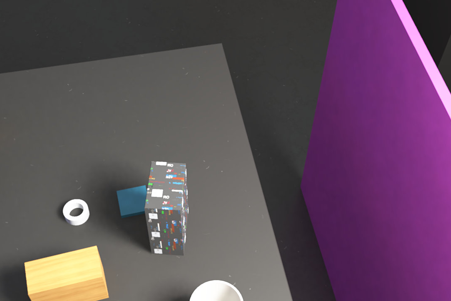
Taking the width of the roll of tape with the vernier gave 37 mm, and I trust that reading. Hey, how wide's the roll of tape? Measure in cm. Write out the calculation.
Real size = 3.7 cm (given)
There's nothing to calculate: the width is 3.7 cm.
